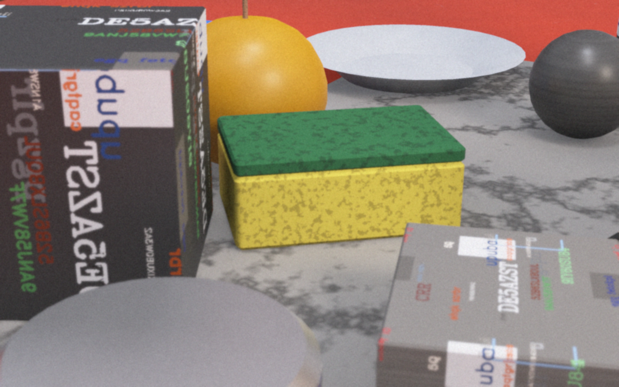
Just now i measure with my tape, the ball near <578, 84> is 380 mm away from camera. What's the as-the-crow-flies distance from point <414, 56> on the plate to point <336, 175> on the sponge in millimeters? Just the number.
240
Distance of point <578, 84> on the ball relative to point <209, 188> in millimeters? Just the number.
159
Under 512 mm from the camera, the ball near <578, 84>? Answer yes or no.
Yes.
